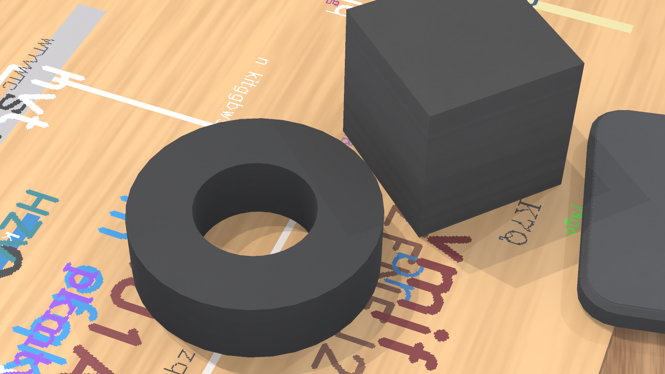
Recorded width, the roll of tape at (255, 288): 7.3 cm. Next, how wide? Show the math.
Physical size = 7.3 cm (from the question)
There's nothing to calculate: the width is 7.3 cm.
